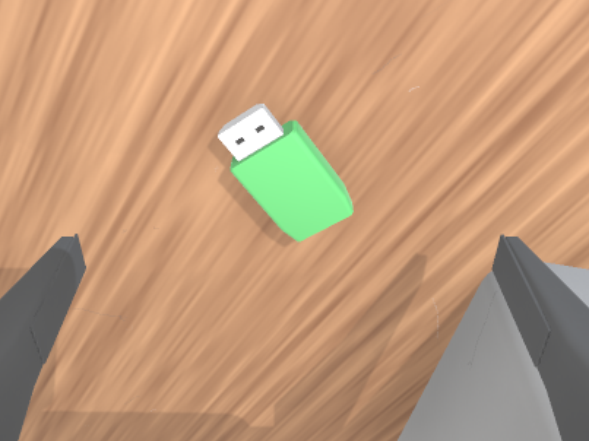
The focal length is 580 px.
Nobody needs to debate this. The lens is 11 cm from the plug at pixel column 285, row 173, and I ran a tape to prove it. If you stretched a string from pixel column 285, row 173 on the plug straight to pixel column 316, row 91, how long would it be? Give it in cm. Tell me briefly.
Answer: 1.6 cm
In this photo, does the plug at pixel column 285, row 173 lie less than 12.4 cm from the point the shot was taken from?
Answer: Yes.
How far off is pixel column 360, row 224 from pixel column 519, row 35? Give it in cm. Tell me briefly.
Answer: 4.7 cm
